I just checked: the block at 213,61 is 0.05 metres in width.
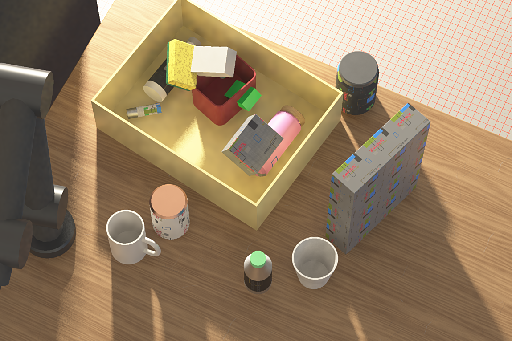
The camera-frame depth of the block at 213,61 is 2.61 metres.
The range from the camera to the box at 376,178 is 2.39 metres.
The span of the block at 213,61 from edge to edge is 0.05 metres.
